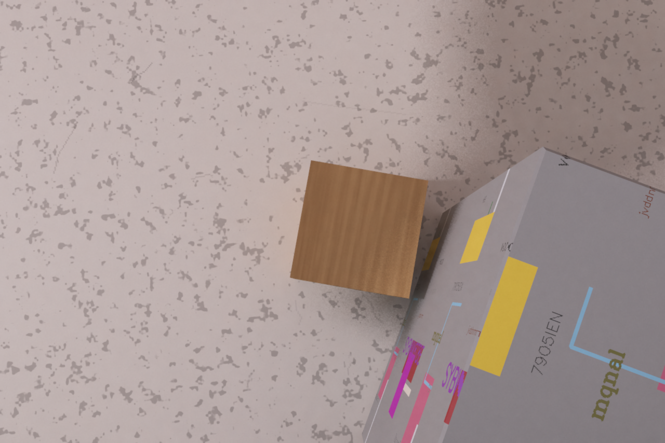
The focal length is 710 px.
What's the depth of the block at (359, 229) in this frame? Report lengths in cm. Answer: approximately 27.5cm
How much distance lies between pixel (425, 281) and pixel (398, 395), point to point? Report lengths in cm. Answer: approximately 5.6cm
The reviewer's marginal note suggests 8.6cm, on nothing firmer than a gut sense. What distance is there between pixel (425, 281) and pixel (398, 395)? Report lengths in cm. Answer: approximately 5.6cm
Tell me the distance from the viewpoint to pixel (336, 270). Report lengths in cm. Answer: approximately 27.3cm
